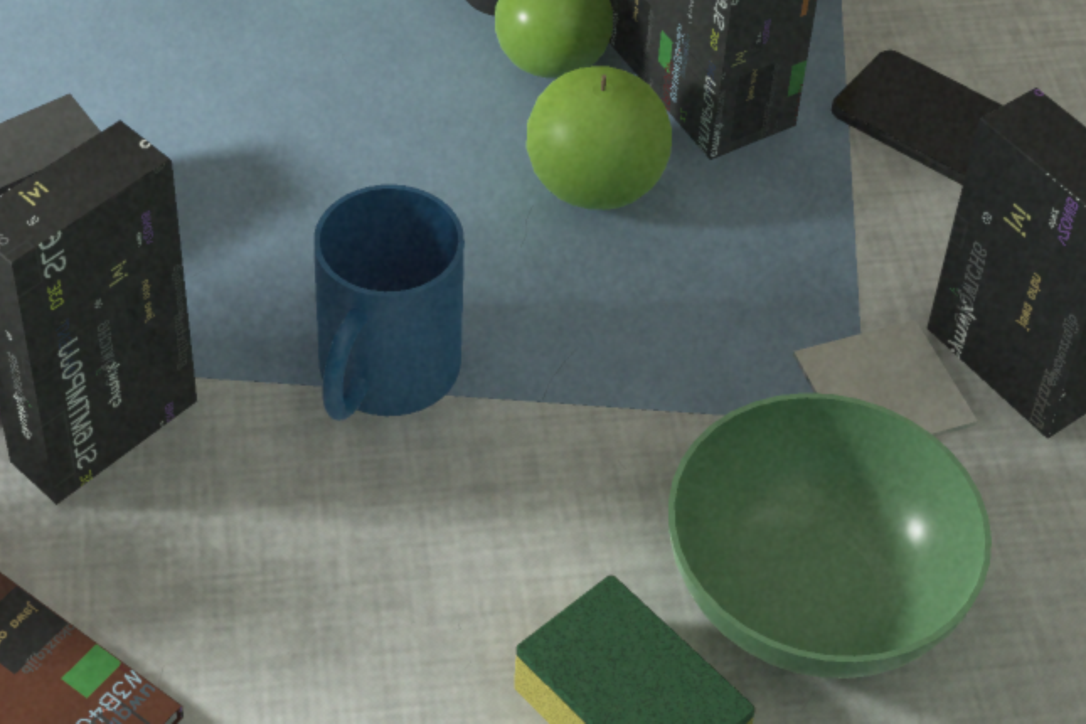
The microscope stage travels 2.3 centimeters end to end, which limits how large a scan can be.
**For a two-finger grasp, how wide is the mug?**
7.2 centimeters

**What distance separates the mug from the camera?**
111.8 centimeters

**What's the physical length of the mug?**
11.8 centimeters

